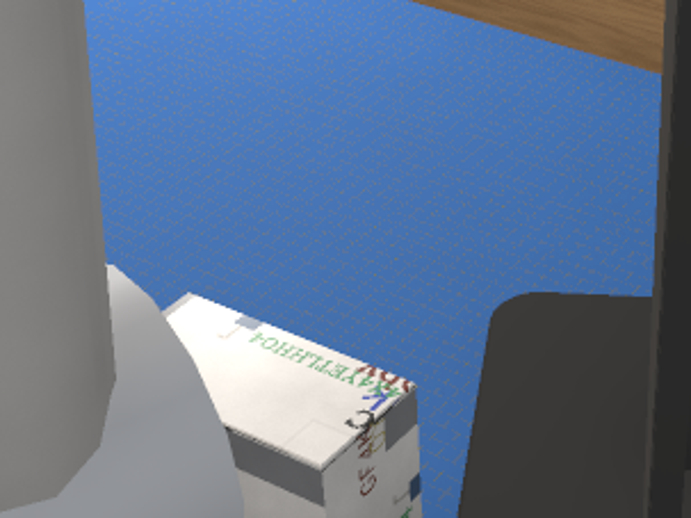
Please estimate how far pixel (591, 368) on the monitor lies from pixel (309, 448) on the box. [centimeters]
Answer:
19.9 cm
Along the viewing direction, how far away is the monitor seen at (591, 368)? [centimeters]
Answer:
85.8 cm
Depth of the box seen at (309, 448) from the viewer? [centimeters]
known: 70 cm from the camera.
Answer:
70 cm
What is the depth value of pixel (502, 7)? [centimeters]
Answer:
116.1 cm
